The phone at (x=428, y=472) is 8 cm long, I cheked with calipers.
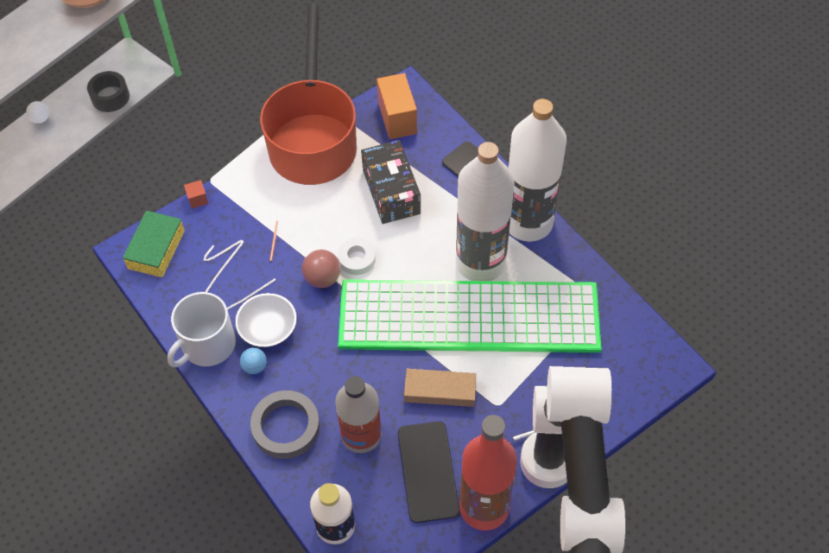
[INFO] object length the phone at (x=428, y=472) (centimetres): 8
